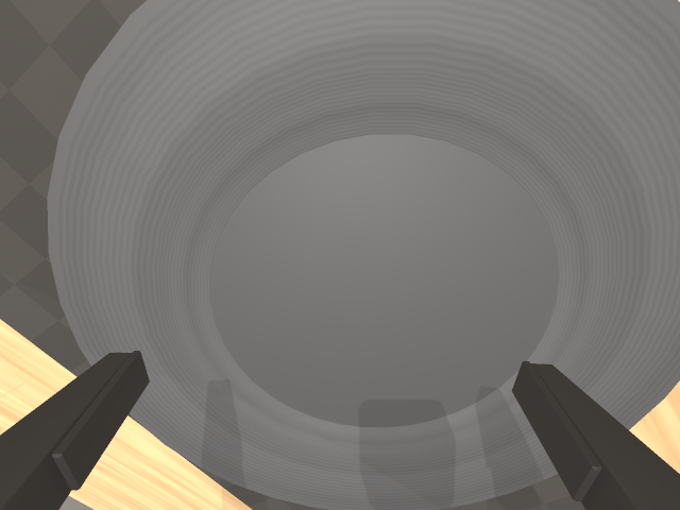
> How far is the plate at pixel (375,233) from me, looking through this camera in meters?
0.117 metres
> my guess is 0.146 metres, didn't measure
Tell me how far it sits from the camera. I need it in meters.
0.117 metres
